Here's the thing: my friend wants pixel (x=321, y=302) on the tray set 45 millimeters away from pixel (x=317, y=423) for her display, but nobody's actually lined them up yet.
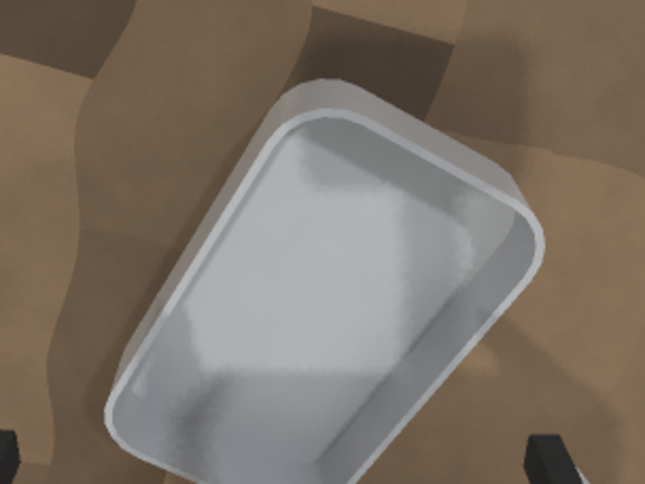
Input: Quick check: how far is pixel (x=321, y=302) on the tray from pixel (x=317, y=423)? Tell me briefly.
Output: Just about 56 millimeters.
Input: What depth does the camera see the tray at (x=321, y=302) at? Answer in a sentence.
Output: Its depth is about 261 millimeters.
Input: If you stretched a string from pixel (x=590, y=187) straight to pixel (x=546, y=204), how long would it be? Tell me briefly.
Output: Somewhere around 15 millimeters.
